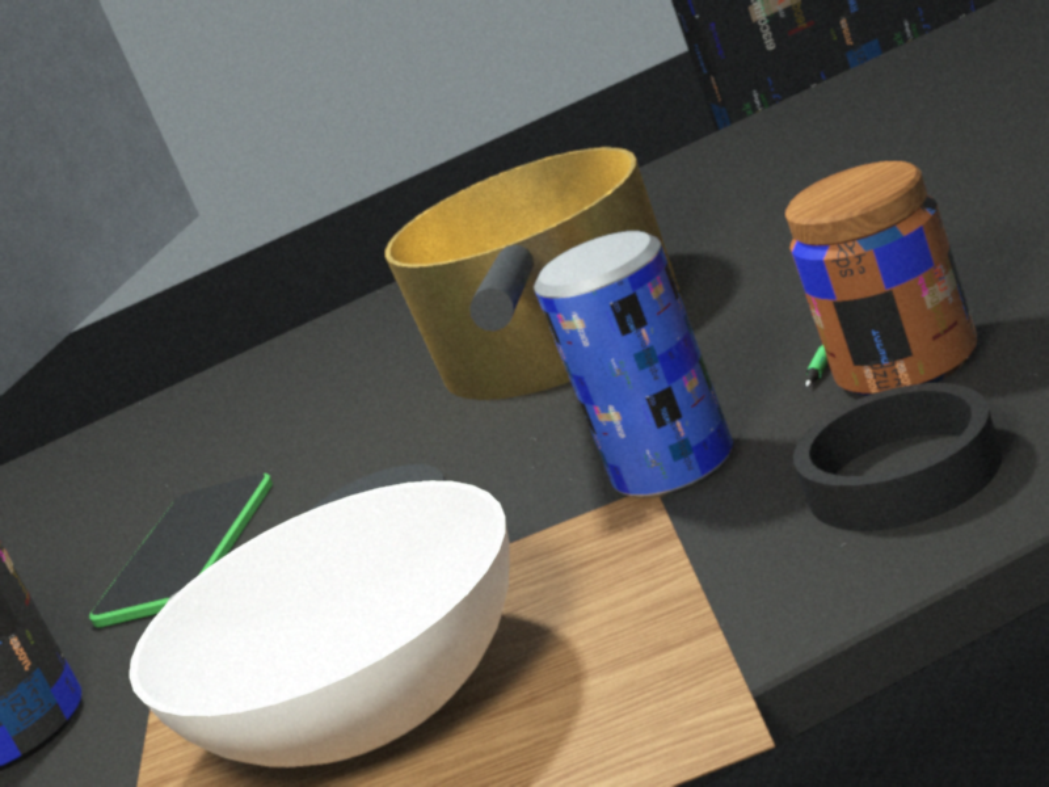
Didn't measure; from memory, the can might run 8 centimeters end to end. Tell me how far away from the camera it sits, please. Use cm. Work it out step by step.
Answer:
Physical size ≈ 13.2 cm
Opposite edges: (587, 242), (686, 488)
Size in pixels = sqrt((686 - 587)^2 + (488 - 242)^2) = 265 px
Focal length ≈ 1760 px
Depth = focal length * physical size / size in pixels = 1760 * 13.2 / 265 = 87.7 cm
